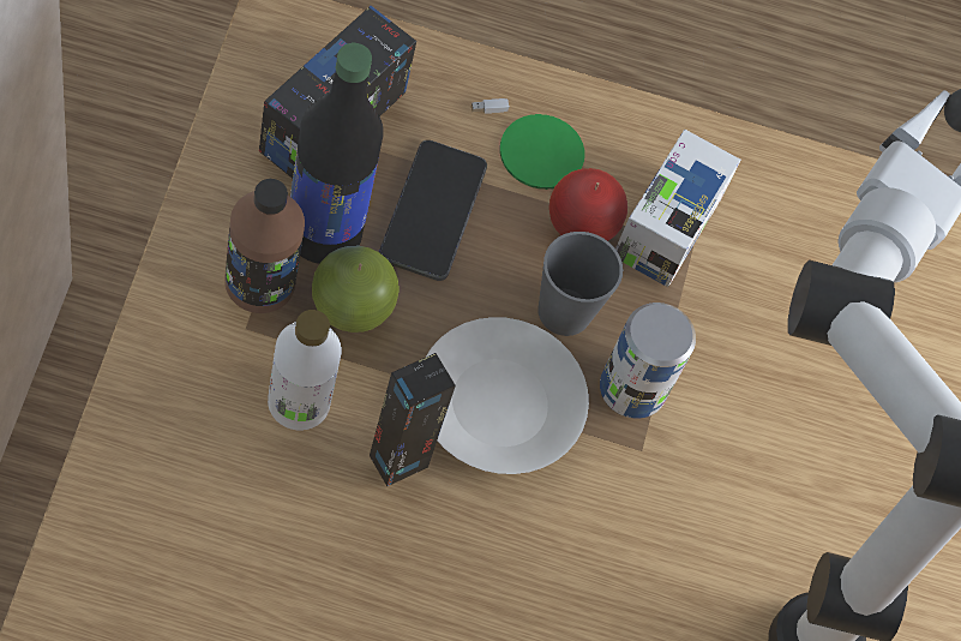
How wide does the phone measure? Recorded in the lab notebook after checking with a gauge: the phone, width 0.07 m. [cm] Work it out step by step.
True size = 7.0 cm (from the question)
So the width is 7.0 cm.
